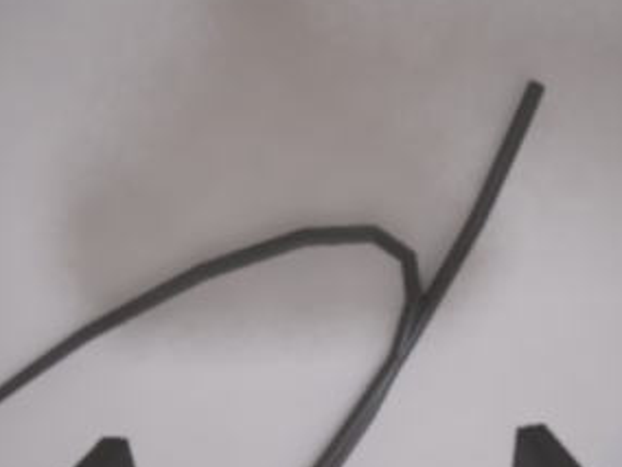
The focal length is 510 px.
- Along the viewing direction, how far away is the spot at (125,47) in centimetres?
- 17.8cm.
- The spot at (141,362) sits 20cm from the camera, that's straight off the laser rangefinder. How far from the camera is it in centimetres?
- 20cm.
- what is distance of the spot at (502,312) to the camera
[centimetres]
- 18.8cm.
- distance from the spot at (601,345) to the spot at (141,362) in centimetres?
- 19.5cm.
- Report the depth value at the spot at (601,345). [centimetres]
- 18.7cm.
